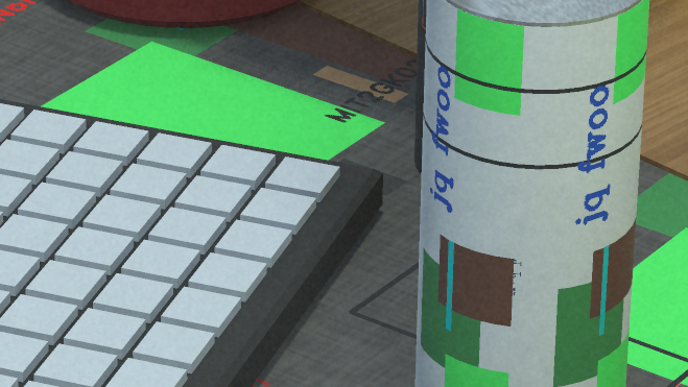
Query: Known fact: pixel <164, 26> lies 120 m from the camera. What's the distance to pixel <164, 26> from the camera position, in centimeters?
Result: I think there's been a mix-up: it looks like 117 cm, not 120 m.
